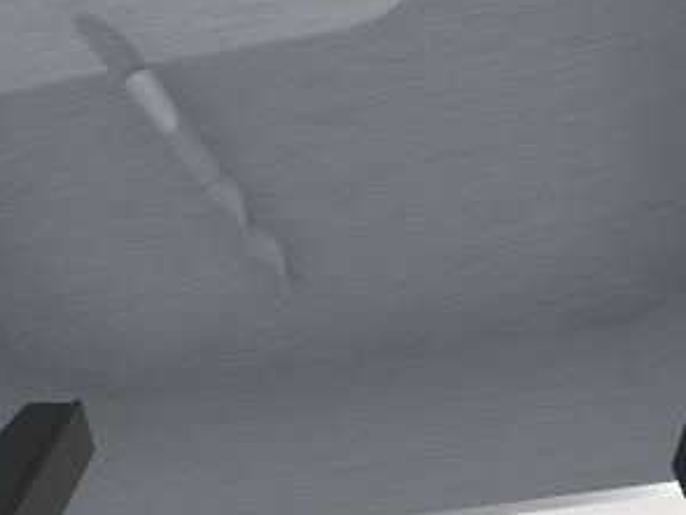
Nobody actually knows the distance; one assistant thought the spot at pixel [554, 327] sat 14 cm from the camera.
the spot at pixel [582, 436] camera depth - 16 cm
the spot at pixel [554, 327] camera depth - 19 cm
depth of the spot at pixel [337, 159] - 16 cm
